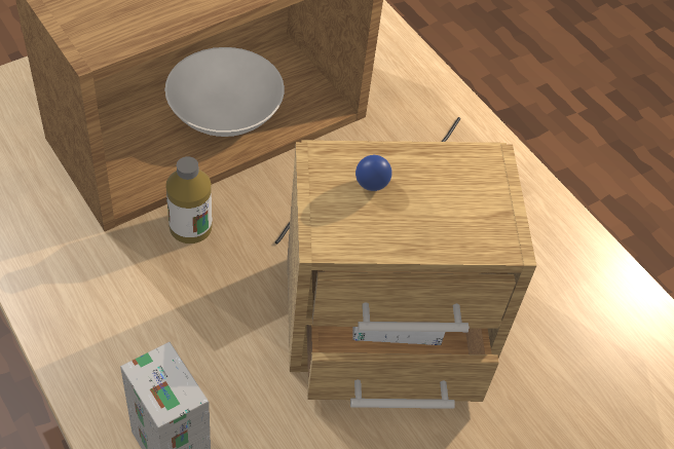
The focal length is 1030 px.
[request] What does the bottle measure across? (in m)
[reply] 0.06 meters
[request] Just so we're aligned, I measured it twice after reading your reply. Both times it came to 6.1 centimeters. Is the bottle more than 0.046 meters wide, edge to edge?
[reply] yes
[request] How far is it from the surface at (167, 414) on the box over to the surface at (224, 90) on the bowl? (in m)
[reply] 0.681 meters
